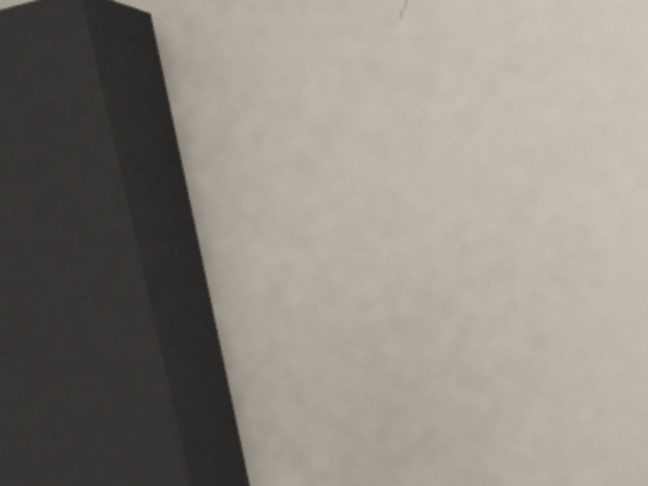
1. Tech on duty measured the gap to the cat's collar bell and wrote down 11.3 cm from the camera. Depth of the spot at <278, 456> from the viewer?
That's 14.3 cm.
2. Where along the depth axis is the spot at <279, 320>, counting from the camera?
Depth: 13.8 cm.
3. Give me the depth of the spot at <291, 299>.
13.6 cm, roughly.
